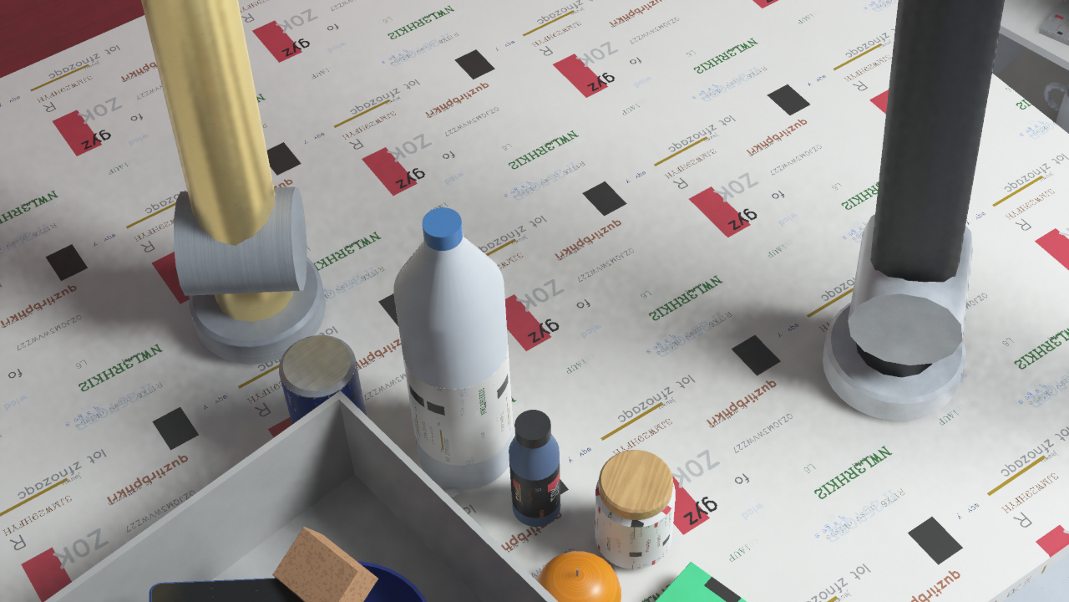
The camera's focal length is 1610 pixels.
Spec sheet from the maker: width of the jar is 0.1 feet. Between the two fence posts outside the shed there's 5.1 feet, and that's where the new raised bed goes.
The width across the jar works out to 0.1 feet.
